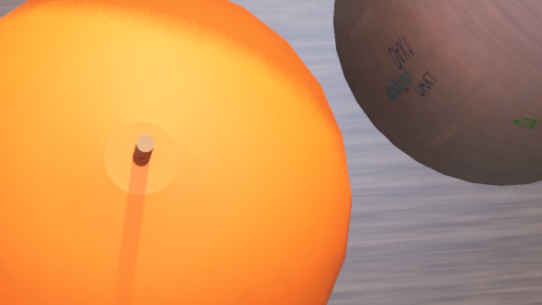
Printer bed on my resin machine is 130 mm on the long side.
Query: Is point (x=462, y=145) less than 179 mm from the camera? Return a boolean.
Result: False
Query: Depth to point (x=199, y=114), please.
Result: 188 mm.
